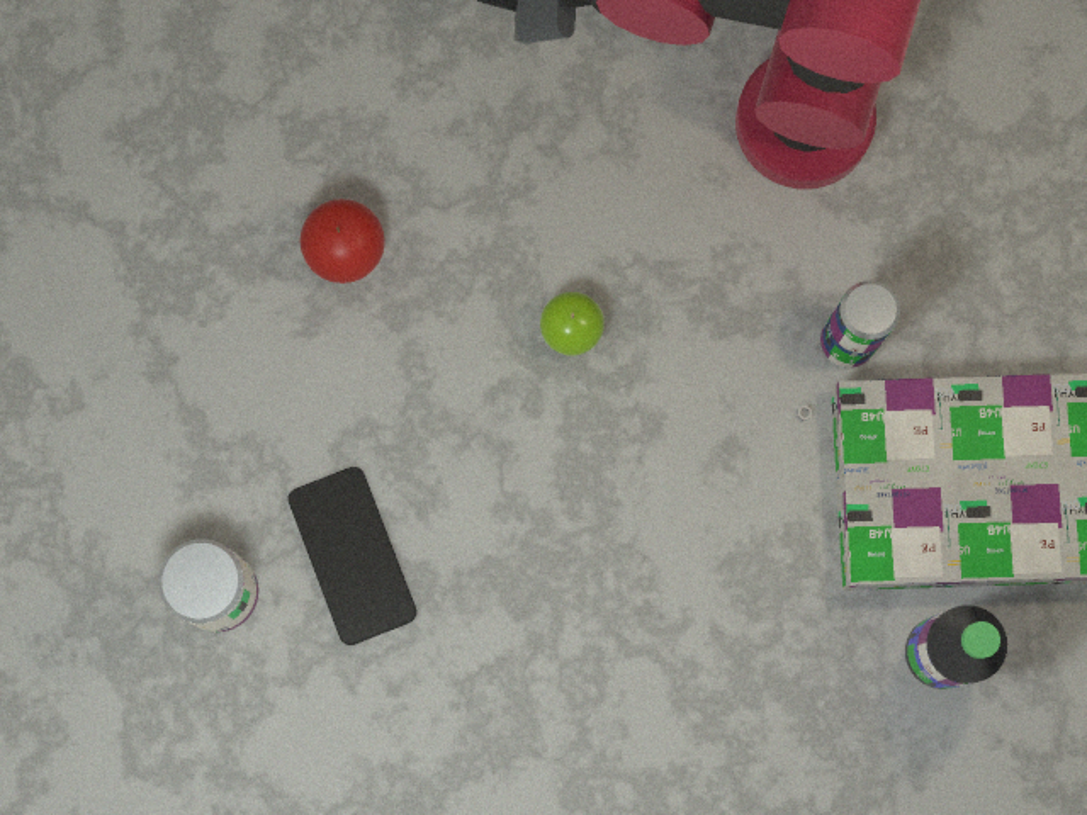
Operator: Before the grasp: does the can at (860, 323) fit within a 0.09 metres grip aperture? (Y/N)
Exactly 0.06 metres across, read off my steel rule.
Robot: Y
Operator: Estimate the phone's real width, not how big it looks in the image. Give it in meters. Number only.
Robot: 0.09
